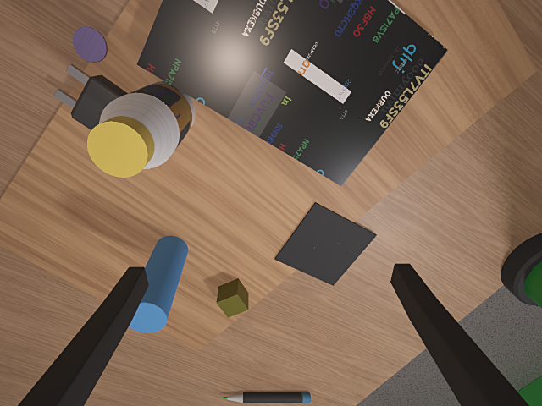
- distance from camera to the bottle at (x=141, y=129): 16cm
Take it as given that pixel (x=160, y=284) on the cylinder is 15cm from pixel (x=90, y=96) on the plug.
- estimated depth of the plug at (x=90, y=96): 23cm
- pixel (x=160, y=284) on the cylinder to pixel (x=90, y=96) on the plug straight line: 15cm
